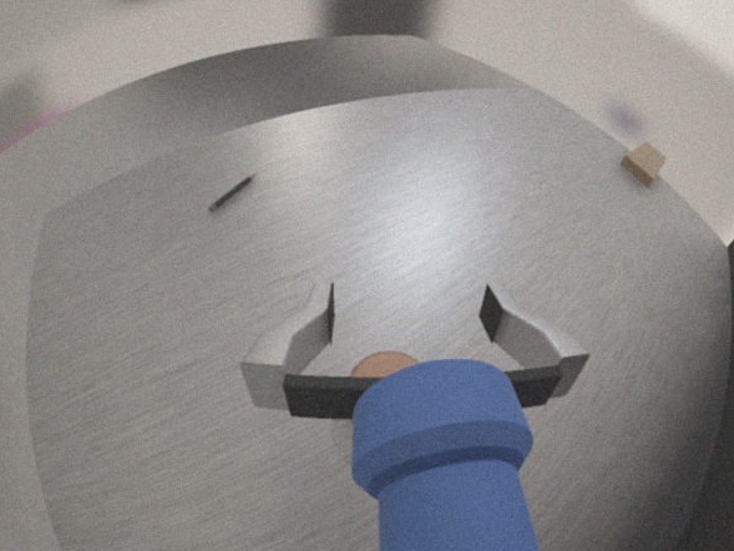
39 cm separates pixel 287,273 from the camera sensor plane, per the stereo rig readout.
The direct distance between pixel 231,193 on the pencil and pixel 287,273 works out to 19.2 cm.
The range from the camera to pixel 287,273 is 39 cm.
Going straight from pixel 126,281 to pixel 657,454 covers 80.7 cm.
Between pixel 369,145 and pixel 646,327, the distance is 63.7 cm.
